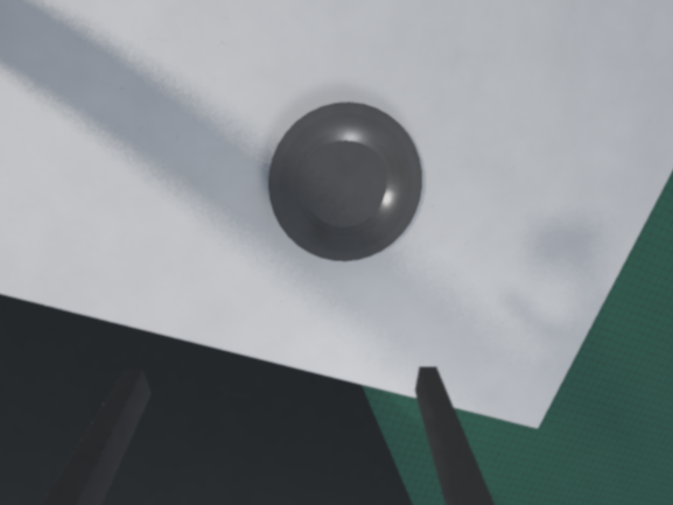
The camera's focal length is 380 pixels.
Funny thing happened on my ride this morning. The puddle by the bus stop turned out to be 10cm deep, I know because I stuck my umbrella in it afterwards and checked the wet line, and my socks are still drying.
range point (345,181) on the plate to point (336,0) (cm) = 16.3
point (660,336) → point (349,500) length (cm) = 139.1
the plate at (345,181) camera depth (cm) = 38.8
